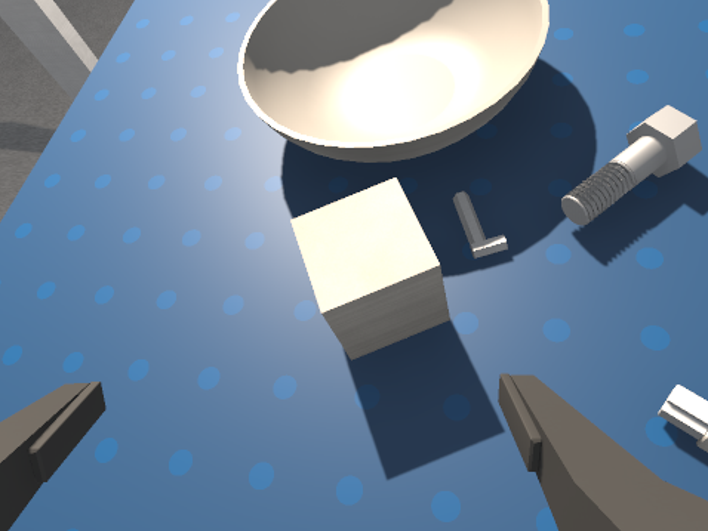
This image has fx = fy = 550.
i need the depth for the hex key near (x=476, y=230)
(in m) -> Its depth is about 0.248 m.
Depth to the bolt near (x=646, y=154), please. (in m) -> Somewhere near 0.233 m.
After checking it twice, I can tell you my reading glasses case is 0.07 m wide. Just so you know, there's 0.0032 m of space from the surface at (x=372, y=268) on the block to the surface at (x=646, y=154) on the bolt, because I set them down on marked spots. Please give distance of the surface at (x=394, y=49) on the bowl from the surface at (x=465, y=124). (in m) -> Somewhere around 0.118 m.
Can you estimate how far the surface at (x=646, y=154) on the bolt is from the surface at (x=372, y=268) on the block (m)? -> About 0.133 m, going by the photo. Is 0.0032 m a typo?
